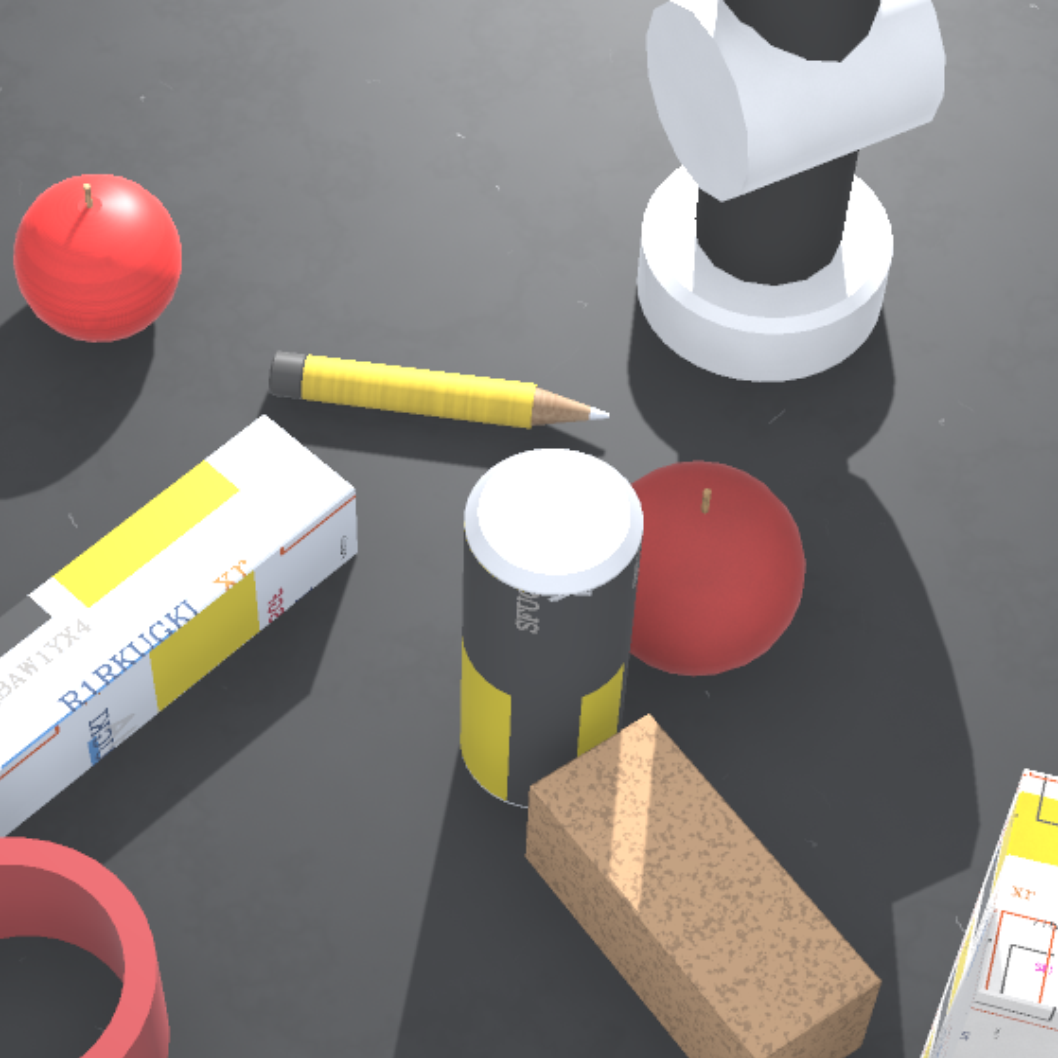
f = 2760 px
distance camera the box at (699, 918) About 838 mm from the camera.
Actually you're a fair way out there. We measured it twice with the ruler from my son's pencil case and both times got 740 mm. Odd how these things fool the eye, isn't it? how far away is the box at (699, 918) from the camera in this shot It's 740 mm away.
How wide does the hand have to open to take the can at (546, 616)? 45 mm
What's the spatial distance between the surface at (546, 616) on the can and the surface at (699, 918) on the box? 94 mm
